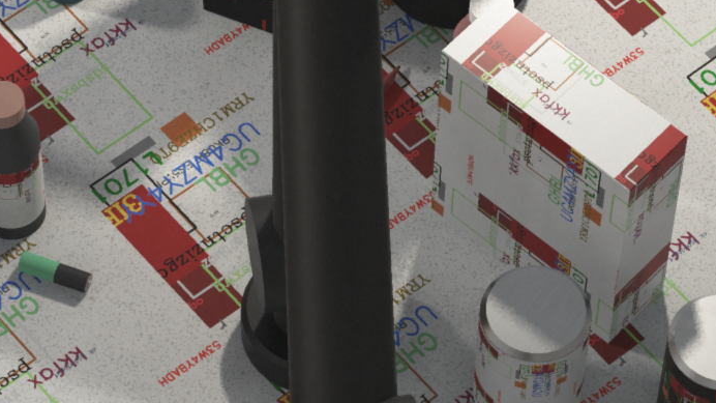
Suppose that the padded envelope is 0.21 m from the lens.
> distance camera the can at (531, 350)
2.63 m
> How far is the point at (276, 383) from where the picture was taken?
2.73 m
